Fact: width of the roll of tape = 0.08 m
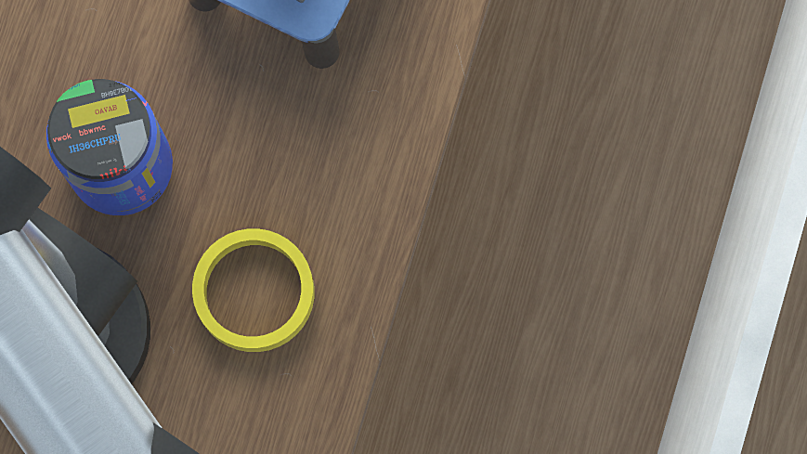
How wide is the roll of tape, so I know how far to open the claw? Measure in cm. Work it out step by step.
Physical size = 8.0 cm (as stated)
So the width is 8.0 cm.
